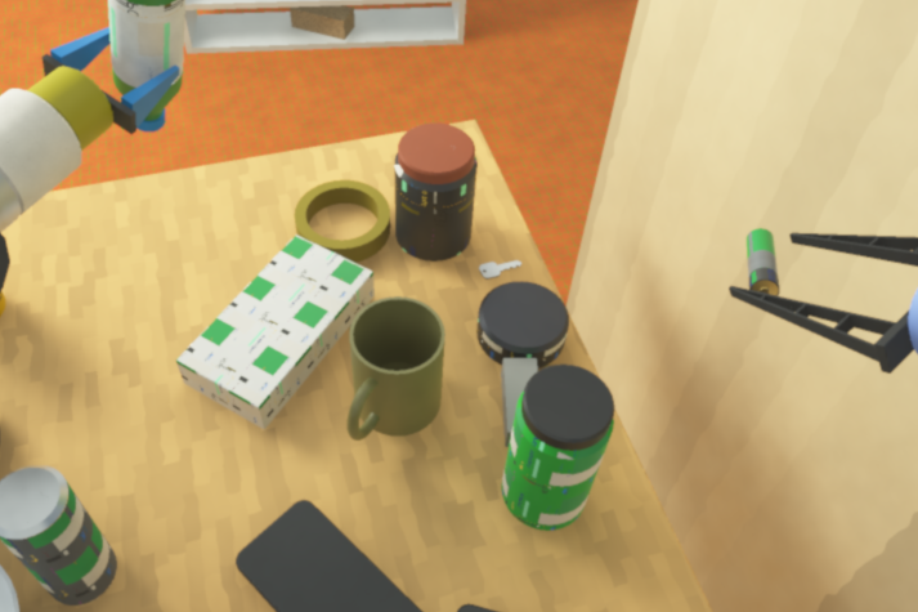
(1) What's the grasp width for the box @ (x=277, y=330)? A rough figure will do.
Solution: approx. 10 cm
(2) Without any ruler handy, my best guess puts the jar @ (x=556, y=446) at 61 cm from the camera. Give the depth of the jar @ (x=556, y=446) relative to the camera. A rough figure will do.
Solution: approx. 59 cm
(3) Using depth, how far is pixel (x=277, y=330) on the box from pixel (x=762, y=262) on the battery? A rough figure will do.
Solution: approx. 42 cm
